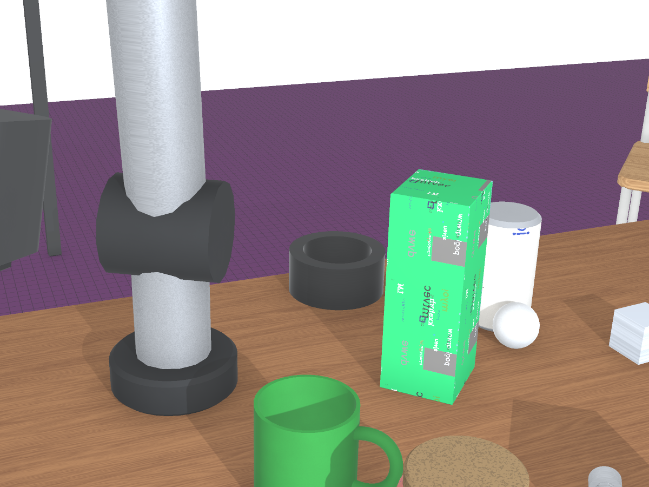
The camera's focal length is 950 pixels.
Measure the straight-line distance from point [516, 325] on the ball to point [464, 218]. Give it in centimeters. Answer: about 18.7 centimetres
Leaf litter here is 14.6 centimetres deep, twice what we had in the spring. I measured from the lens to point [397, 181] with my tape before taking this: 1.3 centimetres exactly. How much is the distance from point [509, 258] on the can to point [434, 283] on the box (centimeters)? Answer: about 15.8 centimetres
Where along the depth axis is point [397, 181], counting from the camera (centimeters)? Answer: It looks closer to 393.1 centimetres, so I'd double-check that 1.3 centimetres.
